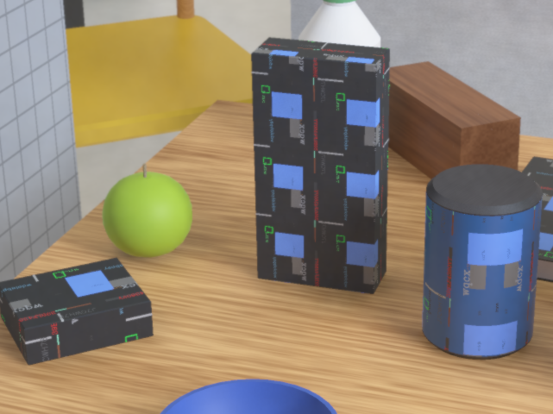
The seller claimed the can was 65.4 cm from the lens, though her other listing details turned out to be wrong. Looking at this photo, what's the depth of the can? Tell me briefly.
That's 86.8 cm.
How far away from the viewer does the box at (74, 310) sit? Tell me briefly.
The camera is 90.2 cm from the box at (74, 310).
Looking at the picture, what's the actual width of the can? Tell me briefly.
I'd put it at 7.1 cm.
